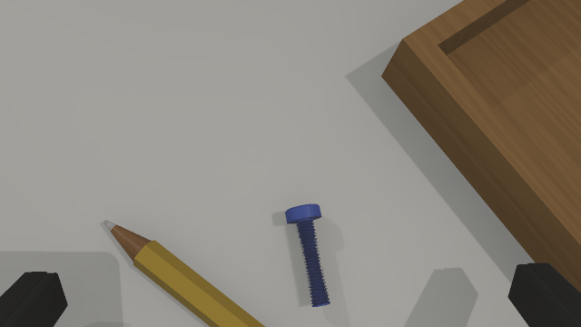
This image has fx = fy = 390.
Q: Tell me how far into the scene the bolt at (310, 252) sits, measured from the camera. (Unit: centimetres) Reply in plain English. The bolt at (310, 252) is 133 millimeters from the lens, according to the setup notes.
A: 13.3 cm, going by the figure you gave.
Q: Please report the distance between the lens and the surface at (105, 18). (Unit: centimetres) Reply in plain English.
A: It's 16.3 cm away.
